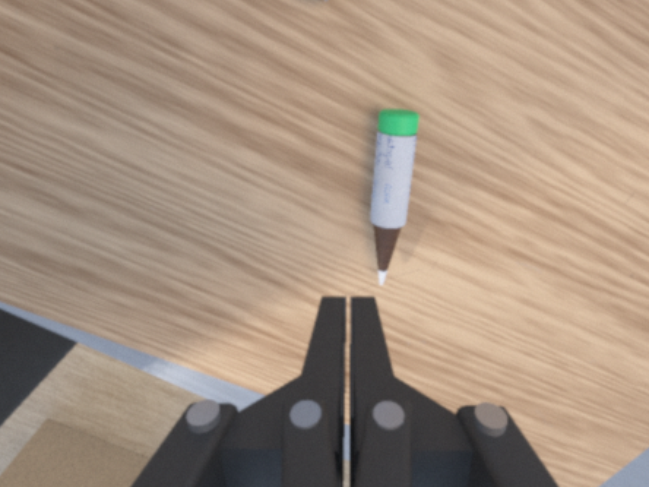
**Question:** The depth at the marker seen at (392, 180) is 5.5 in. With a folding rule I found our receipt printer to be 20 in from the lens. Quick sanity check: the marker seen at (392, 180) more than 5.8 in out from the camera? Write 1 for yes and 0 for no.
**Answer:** 0

